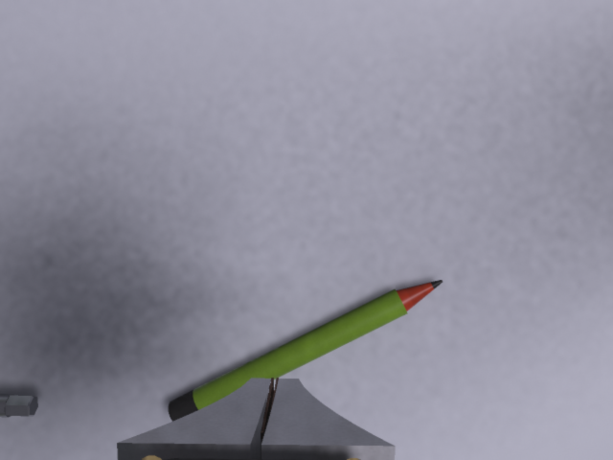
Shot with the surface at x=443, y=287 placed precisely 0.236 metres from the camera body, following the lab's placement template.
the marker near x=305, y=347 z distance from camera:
0.229 metres.
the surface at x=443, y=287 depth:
0.236 metres.
